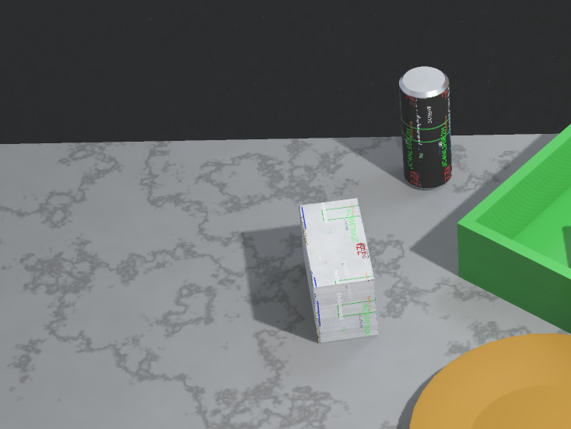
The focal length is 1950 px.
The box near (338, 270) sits 1.93 meters from the camera.
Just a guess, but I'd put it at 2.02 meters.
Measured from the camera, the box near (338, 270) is 1.93 meters away.
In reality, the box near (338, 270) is 0.06 meters wide.
